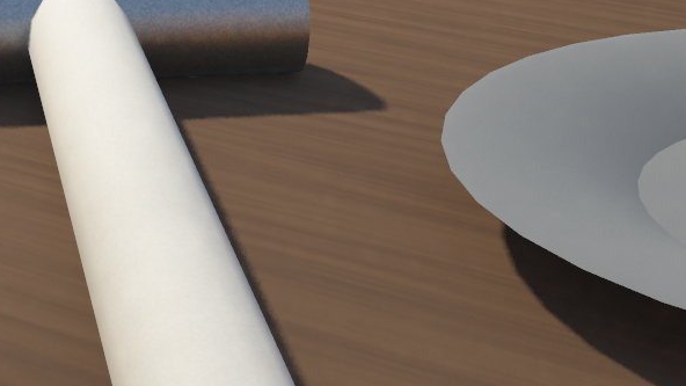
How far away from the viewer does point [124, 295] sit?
251 millimetres.
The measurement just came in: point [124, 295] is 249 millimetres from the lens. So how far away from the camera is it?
249 millimetres.
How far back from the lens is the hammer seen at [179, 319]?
234 millimetres.
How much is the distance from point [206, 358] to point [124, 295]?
31 millimetres.
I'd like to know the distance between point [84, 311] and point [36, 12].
119 millimetres.
